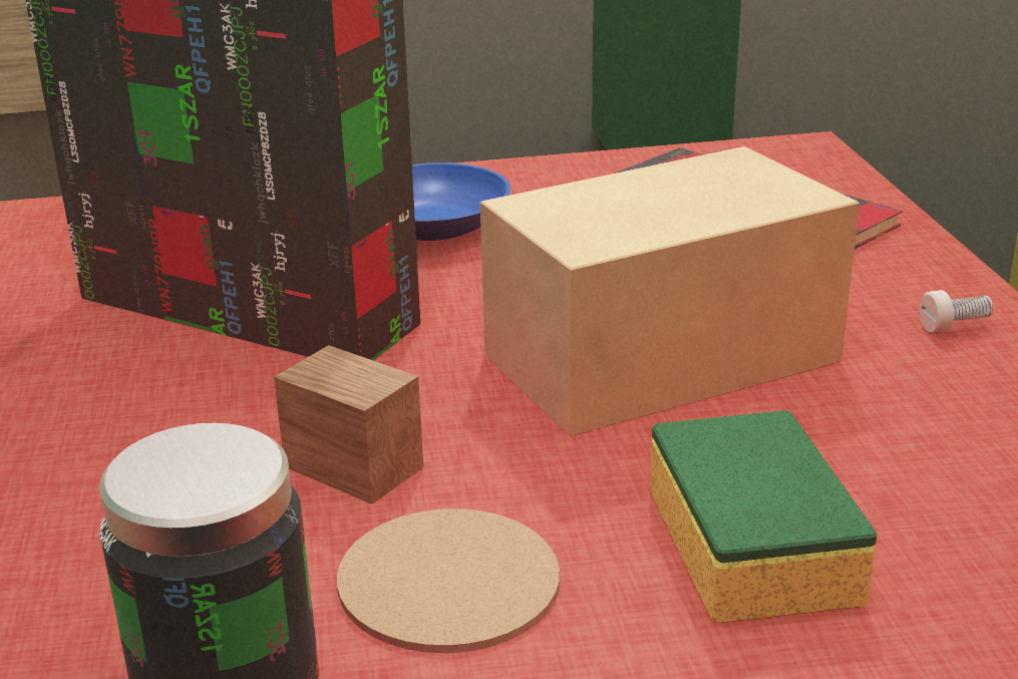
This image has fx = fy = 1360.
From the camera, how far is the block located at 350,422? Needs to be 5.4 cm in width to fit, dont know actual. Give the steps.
Actual span ≈ 7.0 cm
Edge pixels: (277, 399), (421, 449)
Apparent span = √((421 − 277)² + (449 − 399)²) = 152 px
Distance from the camera = focal length × actual span / apparent span = 1360 × 7.0 / 152 = 62.6 cm
